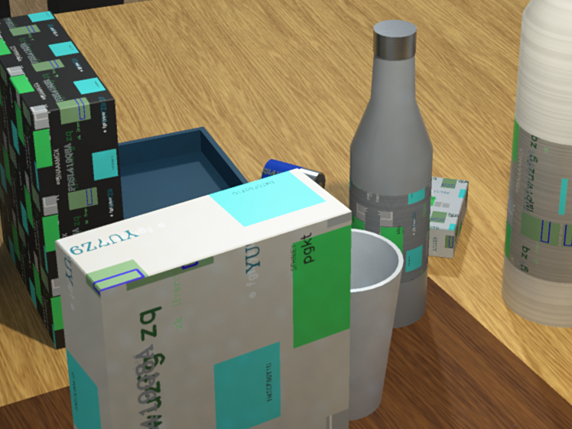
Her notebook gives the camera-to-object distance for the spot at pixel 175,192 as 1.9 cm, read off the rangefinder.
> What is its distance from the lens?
It looks closer to 131.5 cm, so I'd double-check that 1.9 cm.
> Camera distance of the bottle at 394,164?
Roughly 106.5 cm.
